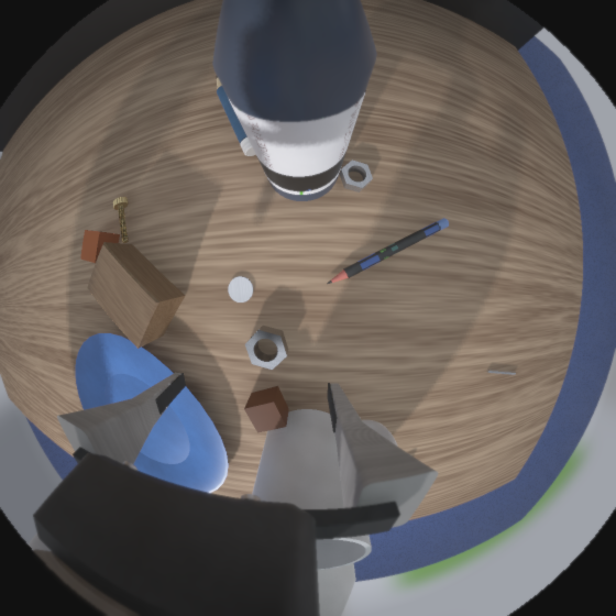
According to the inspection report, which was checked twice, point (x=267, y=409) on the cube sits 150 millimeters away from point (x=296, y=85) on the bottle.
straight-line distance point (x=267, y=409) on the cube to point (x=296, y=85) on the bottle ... 150 millimeters
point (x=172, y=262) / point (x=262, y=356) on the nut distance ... 90 millimeters
